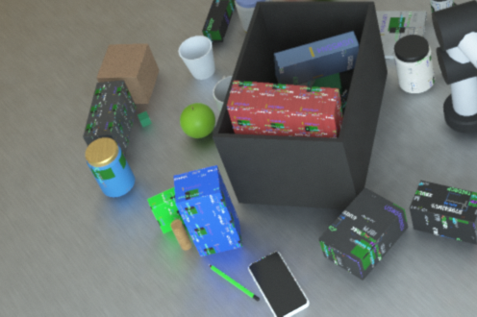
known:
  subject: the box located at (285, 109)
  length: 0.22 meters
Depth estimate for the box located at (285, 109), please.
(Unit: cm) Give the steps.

Real span ≈ 22.0 cm, as given
Endpoints: (227, 107), (341, 111)
Span in the image = √((341 - 227)² + (111 - 107)²) = 114 px
Focal length ≈ 1030 px
Depth = focal length · real span / span in the image = 1030 · 22.0 / 114 = 198.8 cm
